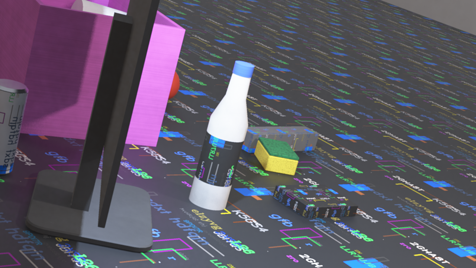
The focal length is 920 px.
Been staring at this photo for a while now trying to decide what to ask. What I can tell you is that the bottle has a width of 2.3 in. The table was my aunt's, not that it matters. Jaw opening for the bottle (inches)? 2.3 in.
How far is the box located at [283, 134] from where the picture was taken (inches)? 70.4 in.
